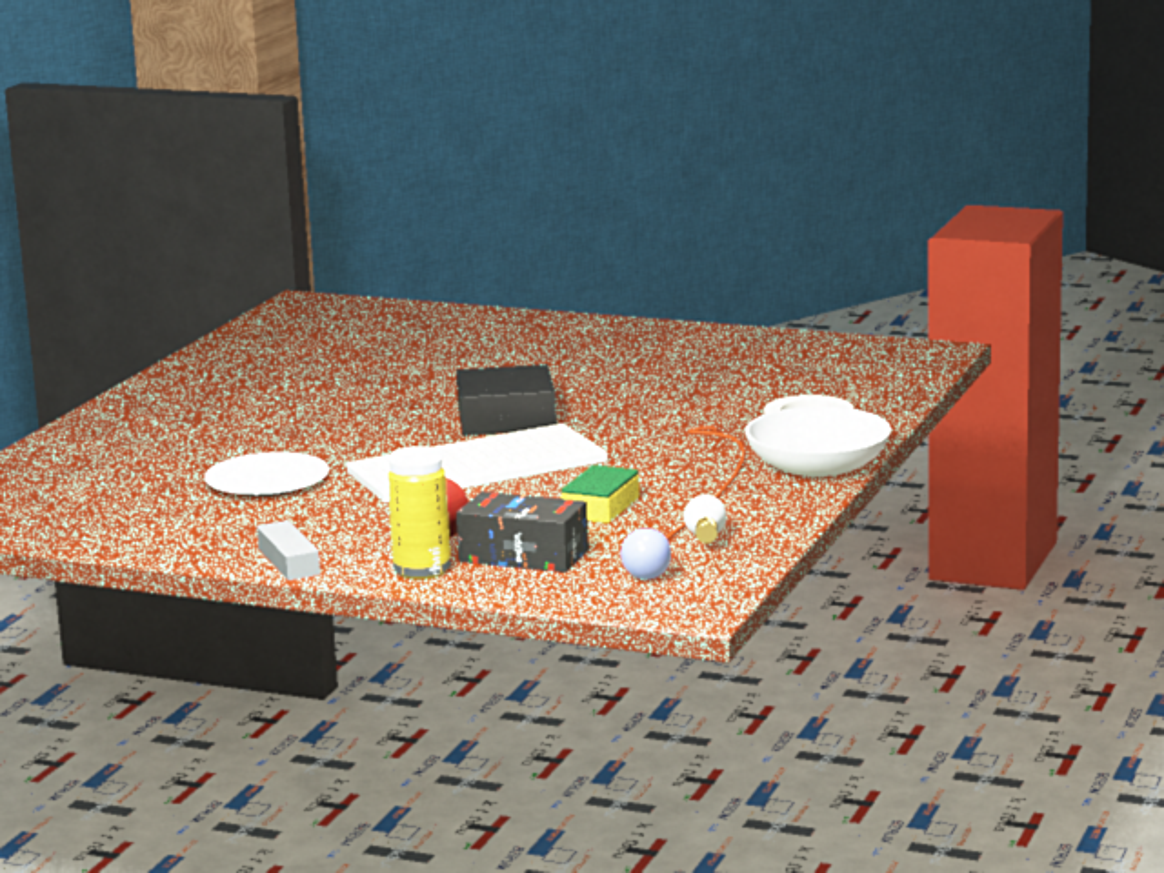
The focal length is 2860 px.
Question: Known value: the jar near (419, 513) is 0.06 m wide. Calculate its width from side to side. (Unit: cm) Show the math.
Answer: Physical span = 6.0 cm (given)
There's nothing to calculate: the width is 6.0 cm.
